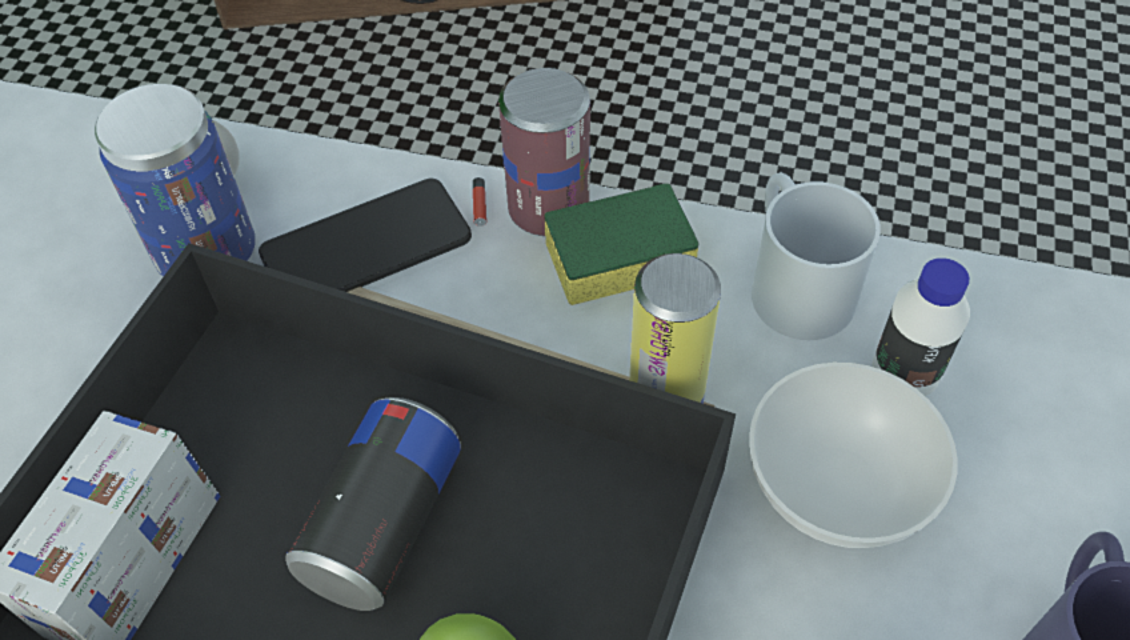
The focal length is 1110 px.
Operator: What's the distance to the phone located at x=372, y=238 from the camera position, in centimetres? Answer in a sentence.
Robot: Its depth is about 87.2cm.
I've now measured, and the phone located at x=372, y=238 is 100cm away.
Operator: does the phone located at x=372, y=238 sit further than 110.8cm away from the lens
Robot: no
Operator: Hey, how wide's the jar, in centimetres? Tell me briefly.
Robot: 8.7cm wide.
